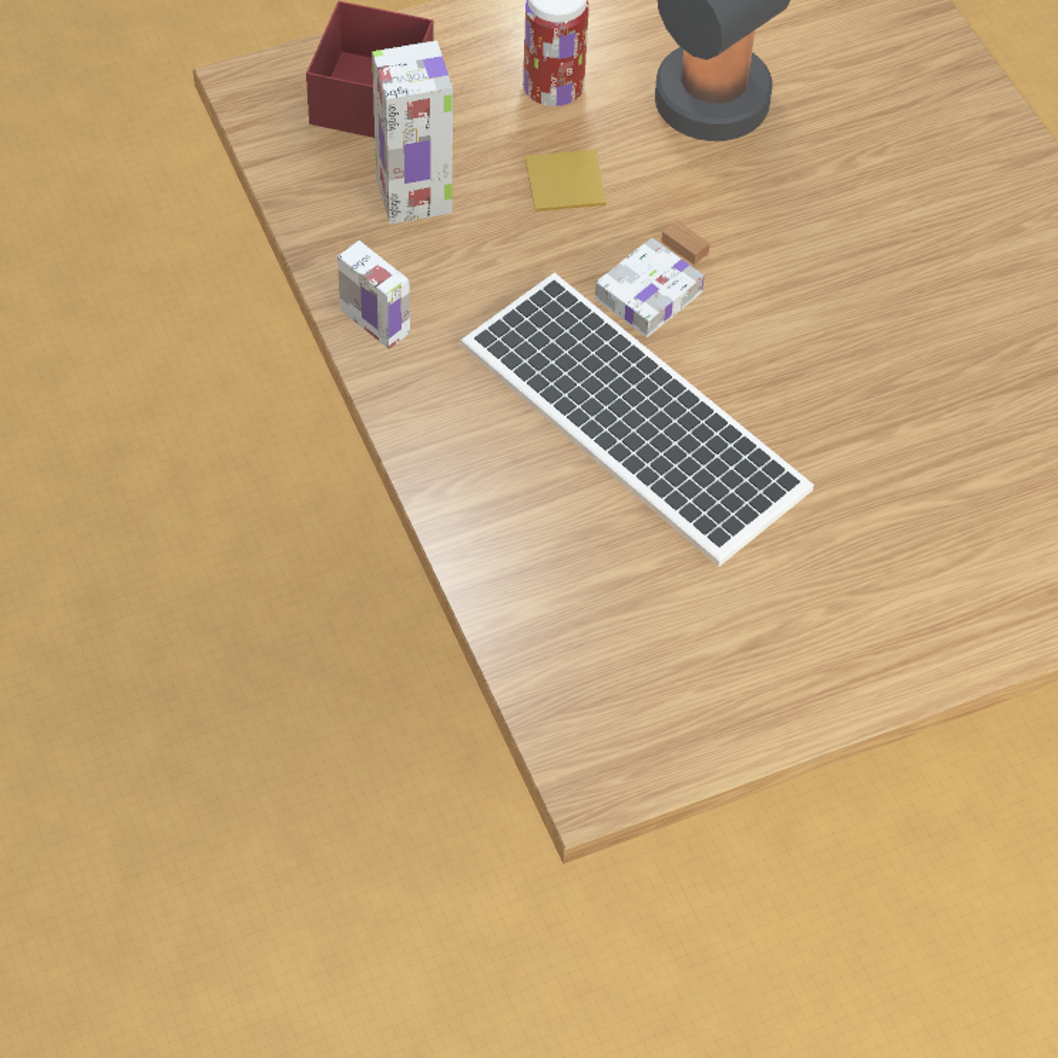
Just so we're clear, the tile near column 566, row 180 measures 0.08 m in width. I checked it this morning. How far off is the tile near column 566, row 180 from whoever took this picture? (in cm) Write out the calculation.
Actual span ≈ 8.0 cm (from the question)
Edge pixels: (530, 183), (600, 177)
Span in pixels = √((600 - 530)² + (183 - 177)²) = 70 px
Focal length ≈ 2580 px
Distance from the camera = focal length × actual span / span in pixels = 2580 × 8.0 / 70 = 294.9 cm
